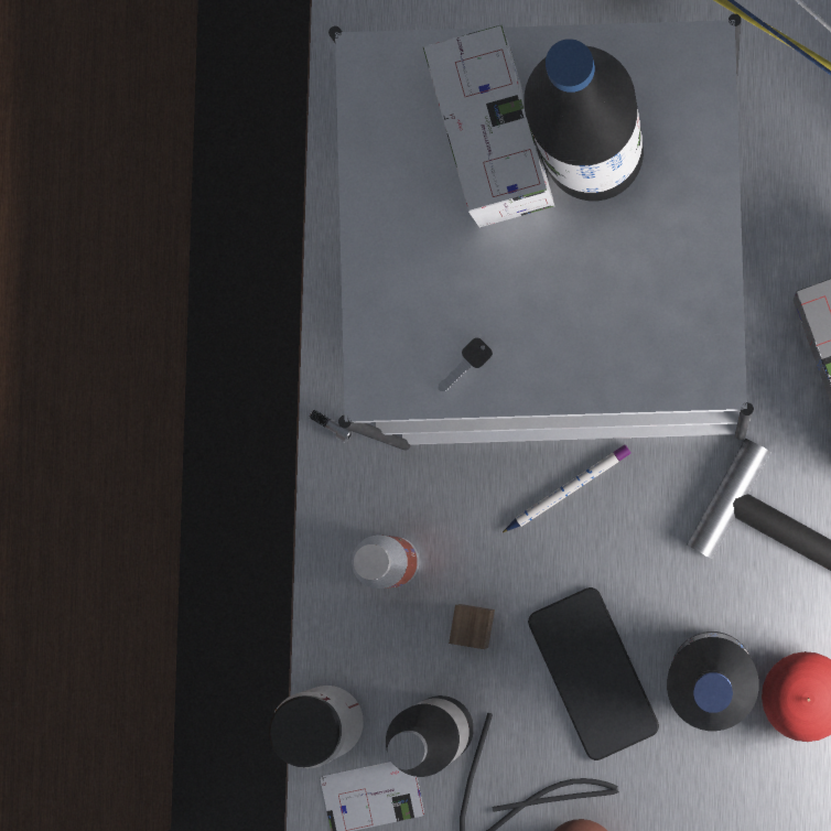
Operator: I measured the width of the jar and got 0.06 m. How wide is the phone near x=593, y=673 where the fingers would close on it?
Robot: 0.07 m.
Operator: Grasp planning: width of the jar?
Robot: 0.06 m.
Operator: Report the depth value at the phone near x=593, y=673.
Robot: 1.88 m.
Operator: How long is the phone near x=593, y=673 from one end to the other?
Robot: 0.14 m.
